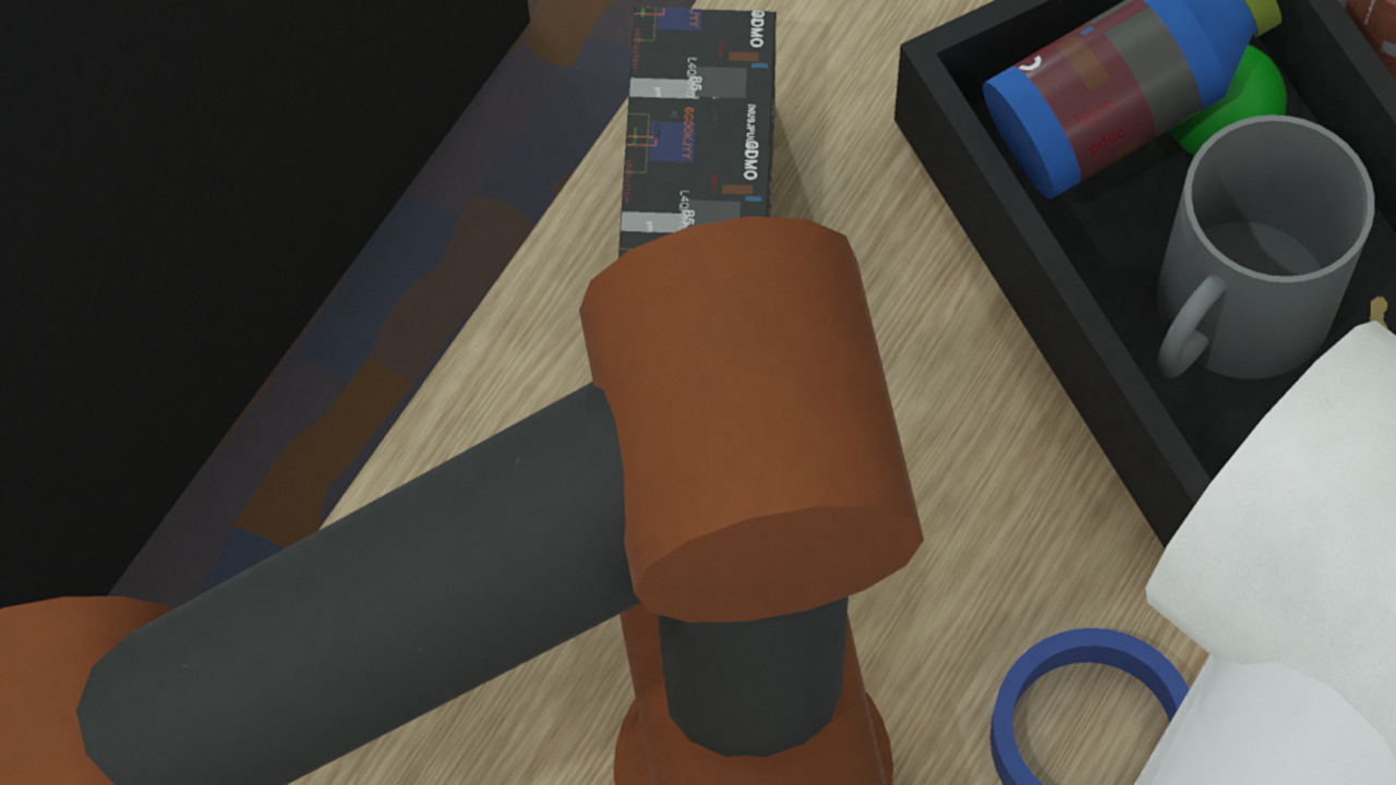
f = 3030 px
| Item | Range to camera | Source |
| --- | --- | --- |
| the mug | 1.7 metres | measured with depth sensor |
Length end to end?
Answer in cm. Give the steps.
Distance = 170.0 cm, as given
Edges: (1230, 376), (1301, 119)
Apparent span = √((1301 − 1230)² + (376 − 119)²) = 267 px
Actual span = distance × apparent span / focal length = 170.0 × 267 / 3030 = 15.0 cm
